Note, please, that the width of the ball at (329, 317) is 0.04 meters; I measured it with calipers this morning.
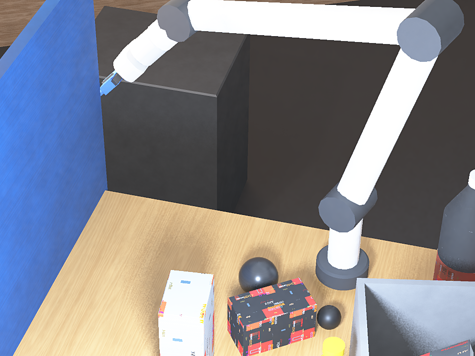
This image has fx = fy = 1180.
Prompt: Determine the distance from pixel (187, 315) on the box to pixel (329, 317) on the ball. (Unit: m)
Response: 0.3 meters

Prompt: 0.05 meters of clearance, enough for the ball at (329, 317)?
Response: yep

